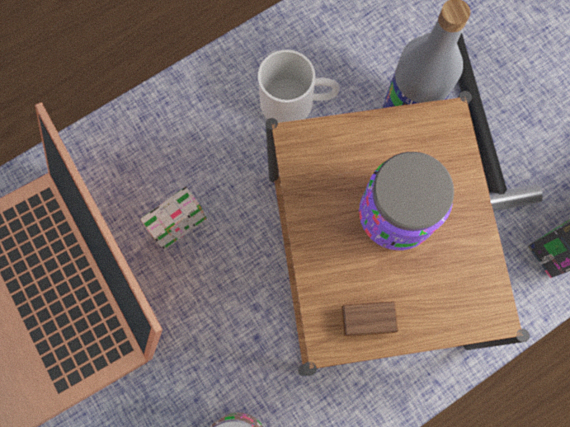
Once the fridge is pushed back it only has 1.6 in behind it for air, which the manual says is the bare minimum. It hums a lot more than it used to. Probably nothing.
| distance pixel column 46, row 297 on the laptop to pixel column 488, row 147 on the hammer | 26 in |
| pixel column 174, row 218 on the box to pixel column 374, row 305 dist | 12 in |
